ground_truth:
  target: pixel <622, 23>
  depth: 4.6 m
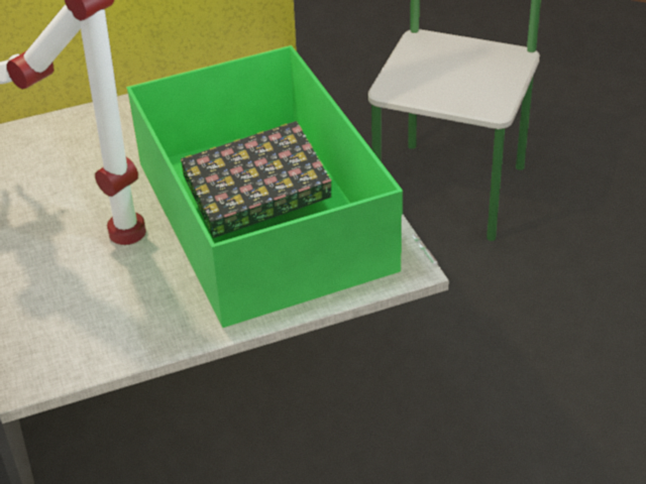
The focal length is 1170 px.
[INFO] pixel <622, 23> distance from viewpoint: 4.6 m
